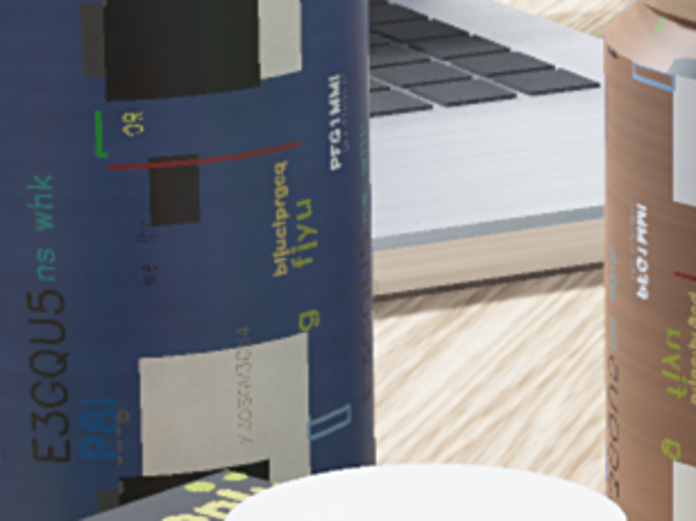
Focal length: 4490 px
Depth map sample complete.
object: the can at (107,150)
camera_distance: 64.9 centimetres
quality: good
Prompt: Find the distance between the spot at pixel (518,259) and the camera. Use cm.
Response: The depth is 95.7 centimetres.

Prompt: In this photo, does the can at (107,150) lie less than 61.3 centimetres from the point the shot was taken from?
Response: no

